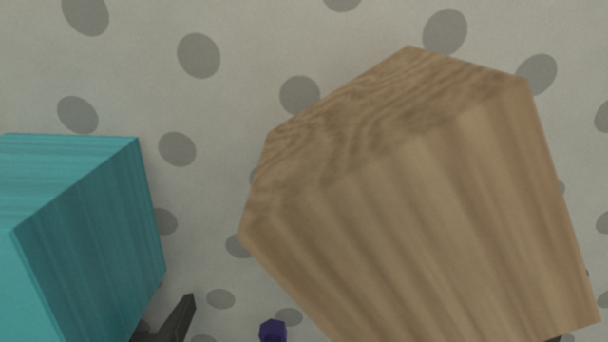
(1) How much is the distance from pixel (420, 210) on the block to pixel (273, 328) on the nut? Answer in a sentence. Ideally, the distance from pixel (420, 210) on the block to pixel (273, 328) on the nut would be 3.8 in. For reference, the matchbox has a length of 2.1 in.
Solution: My estimate is 4.9 in.
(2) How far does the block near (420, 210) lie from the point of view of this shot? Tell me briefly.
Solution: Close to 2.3 in.
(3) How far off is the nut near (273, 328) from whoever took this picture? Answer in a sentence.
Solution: The camera is 6.1 in from the nut near (273, 328).
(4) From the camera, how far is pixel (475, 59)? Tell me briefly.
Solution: Depth: 4 in.
